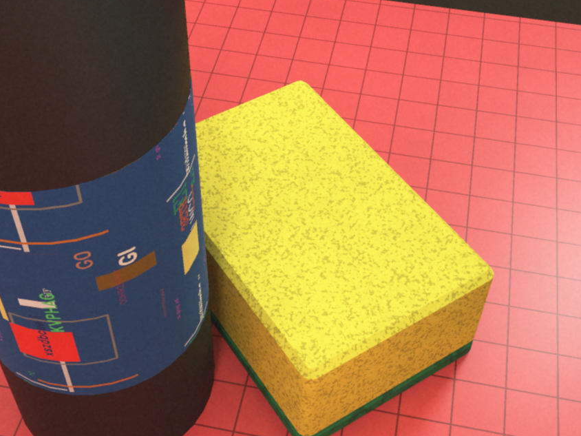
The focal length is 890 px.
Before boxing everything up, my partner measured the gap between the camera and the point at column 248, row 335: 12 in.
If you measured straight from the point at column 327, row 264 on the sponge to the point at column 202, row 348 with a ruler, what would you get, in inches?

About 2 in

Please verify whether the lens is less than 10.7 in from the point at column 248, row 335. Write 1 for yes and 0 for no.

0

